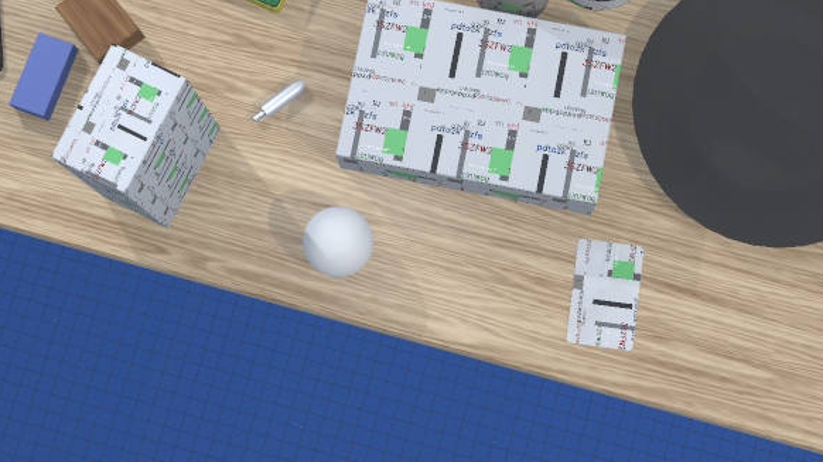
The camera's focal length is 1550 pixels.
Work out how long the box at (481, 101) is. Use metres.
0.21 m
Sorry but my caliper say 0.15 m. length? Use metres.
0.15 m
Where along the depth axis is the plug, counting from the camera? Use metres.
0.92 m
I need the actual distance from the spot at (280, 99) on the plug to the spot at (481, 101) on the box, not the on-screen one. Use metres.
0.12 m
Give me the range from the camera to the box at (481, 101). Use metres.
0.89 m
